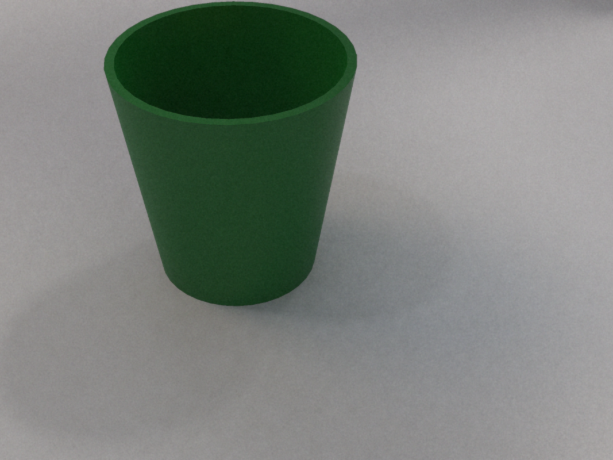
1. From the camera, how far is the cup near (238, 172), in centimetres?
29
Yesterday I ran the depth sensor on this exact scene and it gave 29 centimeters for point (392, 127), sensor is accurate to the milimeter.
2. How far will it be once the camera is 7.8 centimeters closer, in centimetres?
21.2
